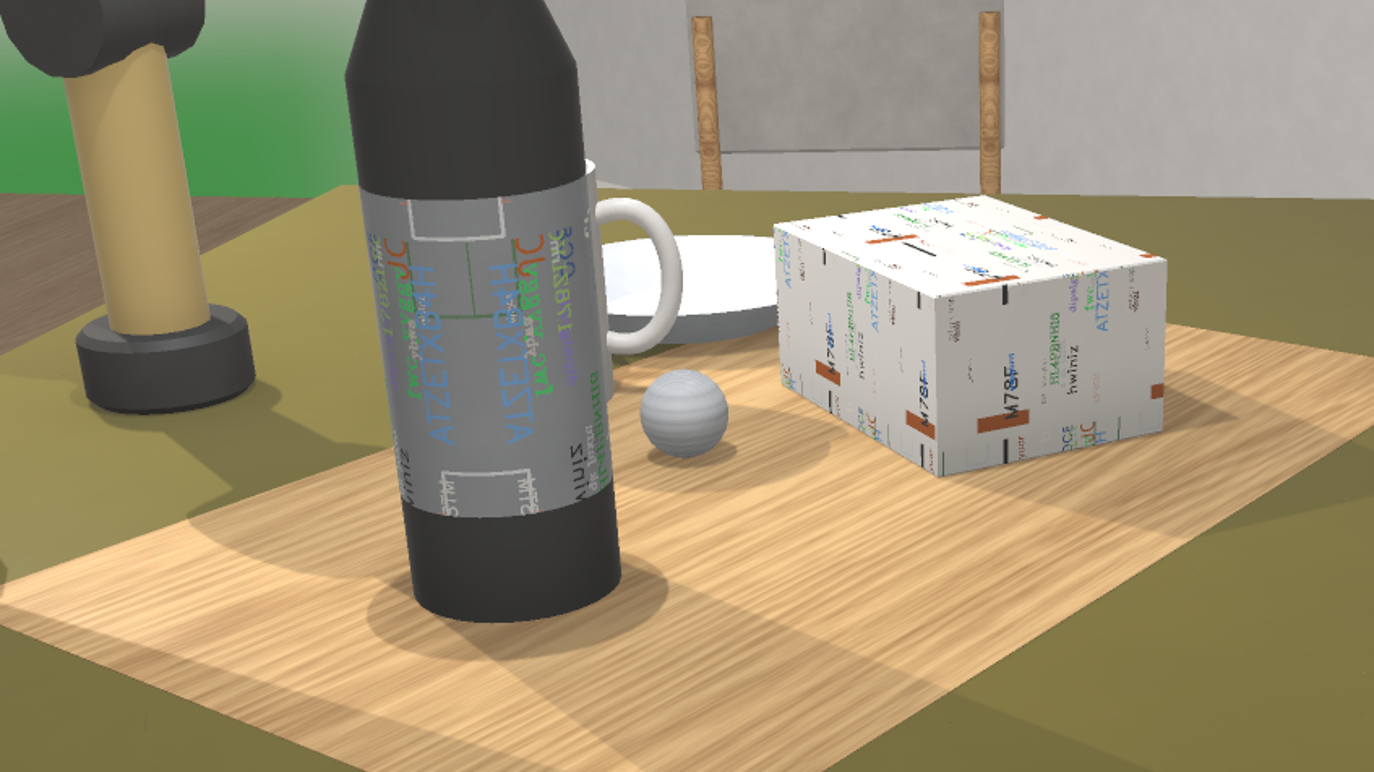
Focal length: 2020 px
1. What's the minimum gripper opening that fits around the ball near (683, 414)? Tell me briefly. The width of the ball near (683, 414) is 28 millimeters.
28 millimeters
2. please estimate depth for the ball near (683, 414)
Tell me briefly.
Depth: 658 millimeters.
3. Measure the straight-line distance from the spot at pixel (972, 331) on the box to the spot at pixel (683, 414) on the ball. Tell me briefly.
99 millimeters
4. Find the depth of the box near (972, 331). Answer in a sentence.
It's 640 millimeters away.
